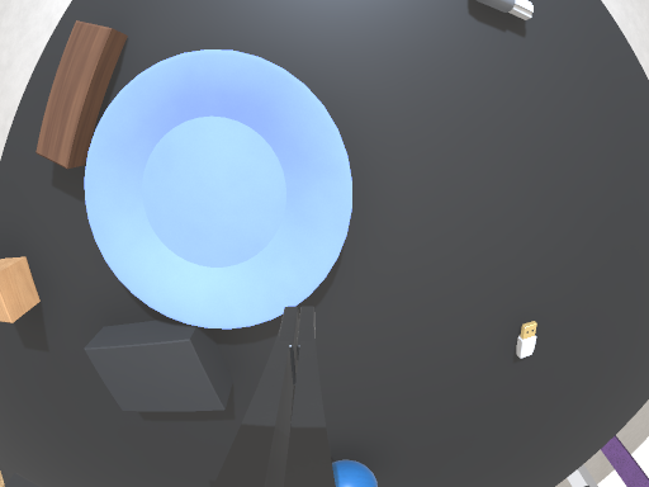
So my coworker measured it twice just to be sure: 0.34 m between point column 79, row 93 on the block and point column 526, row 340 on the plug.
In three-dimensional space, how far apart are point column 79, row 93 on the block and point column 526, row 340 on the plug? 0.34 m
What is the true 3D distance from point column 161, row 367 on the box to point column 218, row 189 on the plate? 0.116 m
